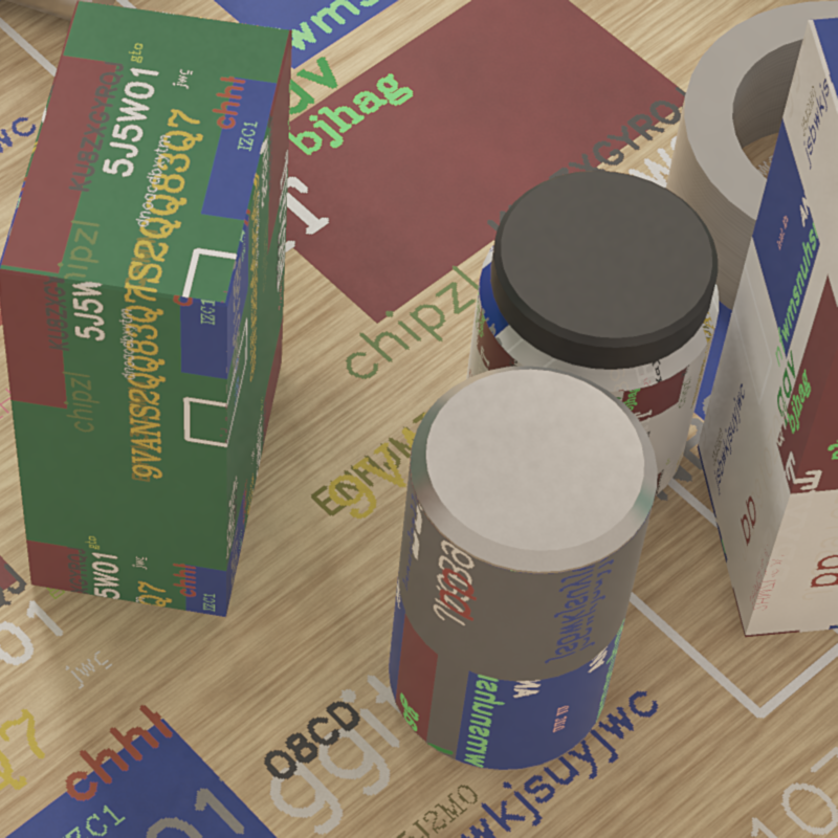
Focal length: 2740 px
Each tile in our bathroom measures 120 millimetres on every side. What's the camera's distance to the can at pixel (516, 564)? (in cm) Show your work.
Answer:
Physical size: about 6.4 cm
Endpoints: (401, 540), (629, 596)
Size in pixels = sqrt((629 - 401)^2 + (596 - 540)^2) = 235 px
Depth = focal length * physical size / size in pixels = 2740 * 6.4 / 235 = 74.6 cm
